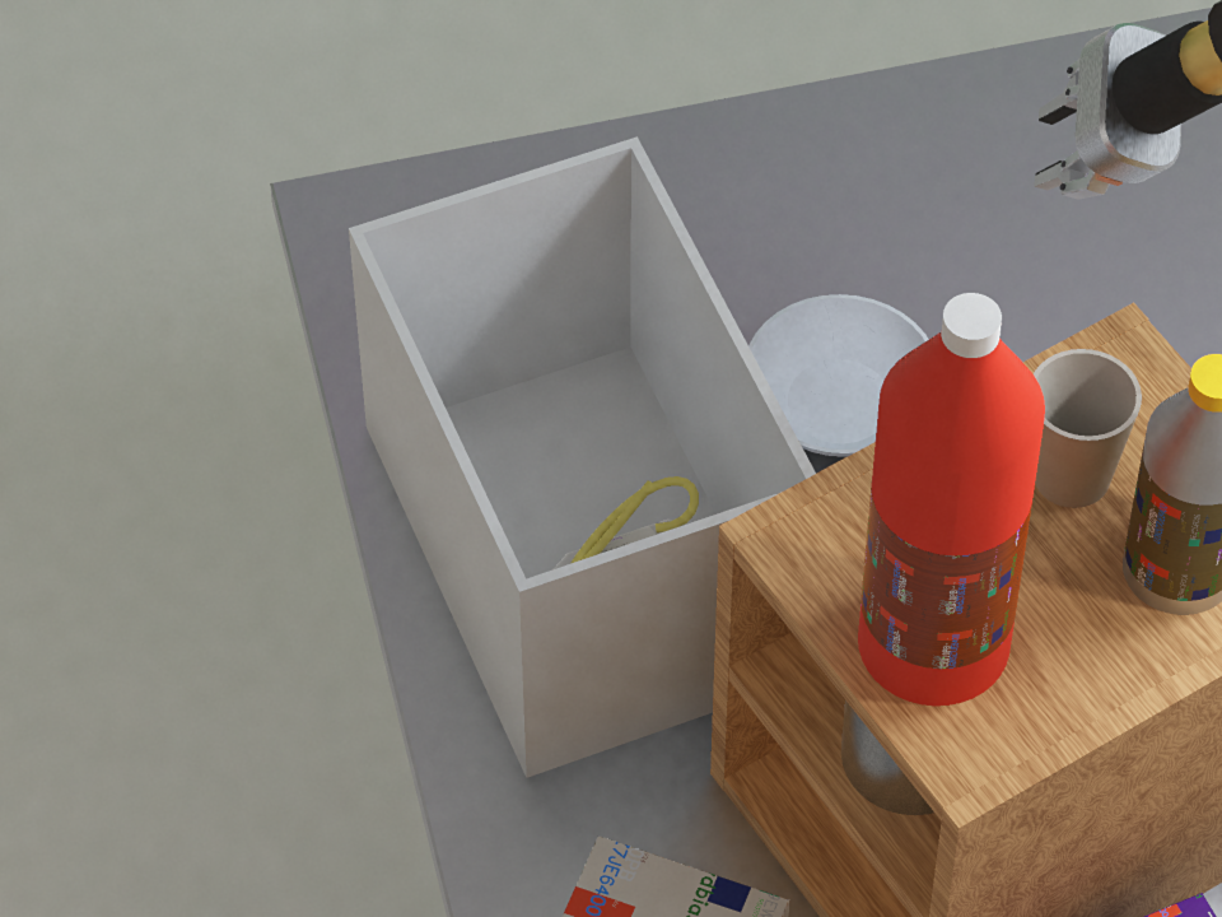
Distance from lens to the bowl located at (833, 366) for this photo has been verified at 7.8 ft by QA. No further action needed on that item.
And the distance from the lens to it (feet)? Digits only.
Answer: 7.8
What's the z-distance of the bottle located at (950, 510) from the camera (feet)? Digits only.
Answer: 6
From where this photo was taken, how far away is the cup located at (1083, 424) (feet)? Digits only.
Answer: 6.7
